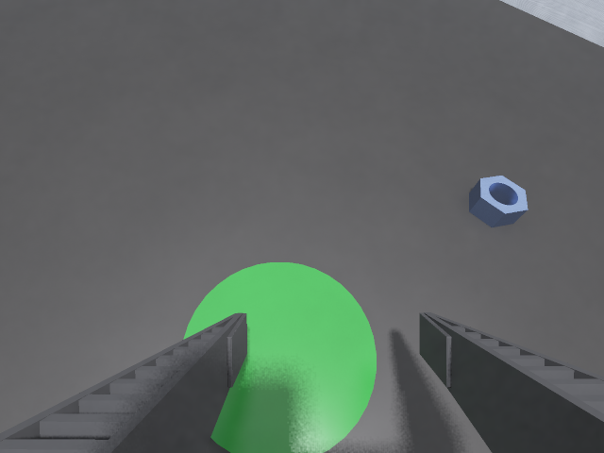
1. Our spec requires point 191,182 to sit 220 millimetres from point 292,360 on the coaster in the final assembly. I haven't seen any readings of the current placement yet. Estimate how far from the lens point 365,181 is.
260 millimetres
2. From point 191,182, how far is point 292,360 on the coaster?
140 millimetres
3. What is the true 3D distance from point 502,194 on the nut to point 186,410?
255 millimetres
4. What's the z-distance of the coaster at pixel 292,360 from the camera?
178 millimetres
